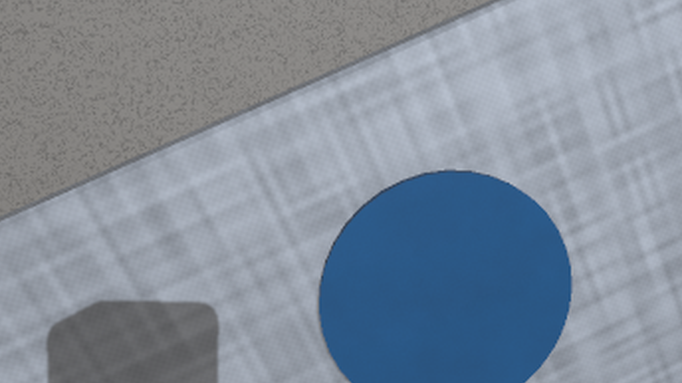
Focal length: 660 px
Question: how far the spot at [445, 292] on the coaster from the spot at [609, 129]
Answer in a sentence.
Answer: That's roughly 0.086 m.

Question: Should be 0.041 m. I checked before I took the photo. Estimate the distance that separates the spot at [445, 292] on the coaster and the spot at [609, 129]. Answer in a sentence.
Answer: I get 0.041 m.

